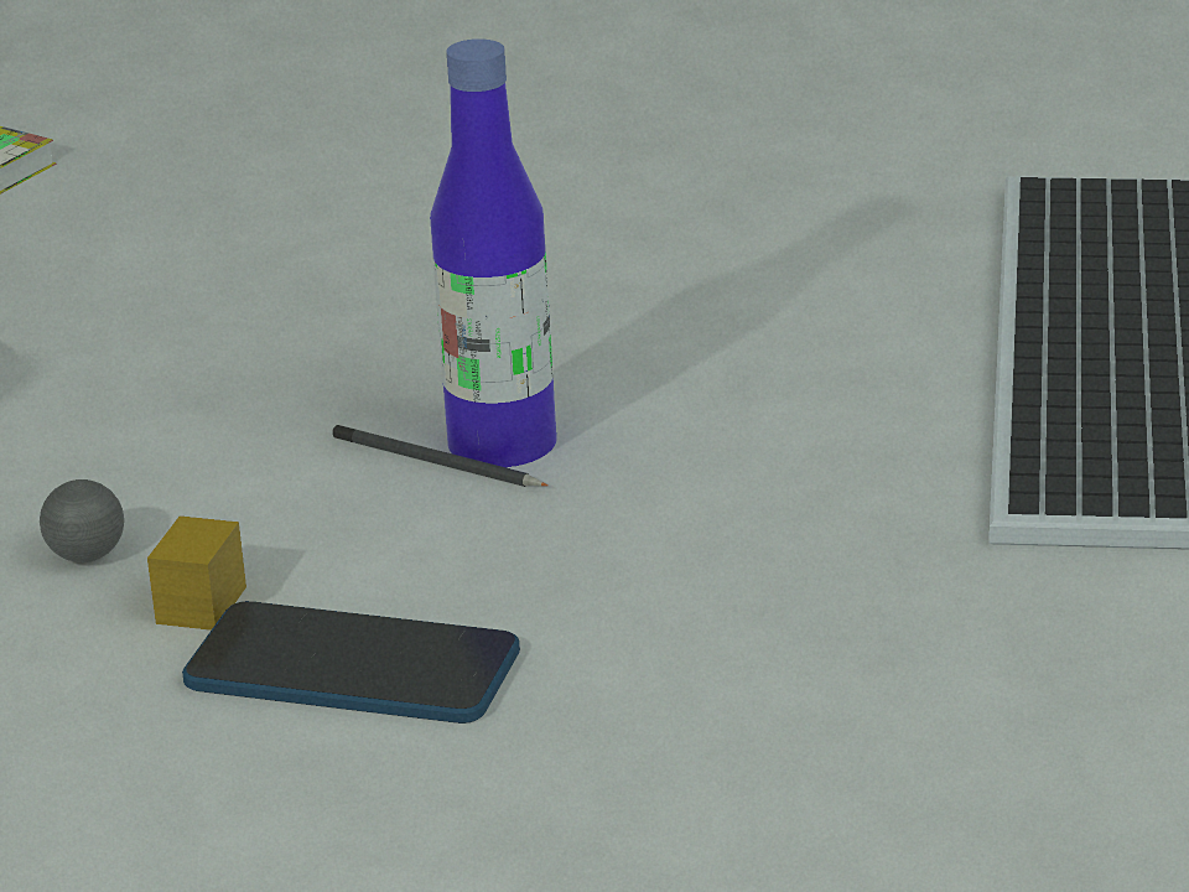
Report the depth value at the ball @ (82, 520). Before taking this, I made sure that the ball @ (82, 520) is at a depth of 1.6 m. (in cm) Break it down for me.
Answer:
Depth ≈ 160.0 cm (as stated)
Answer: 160.0 cm
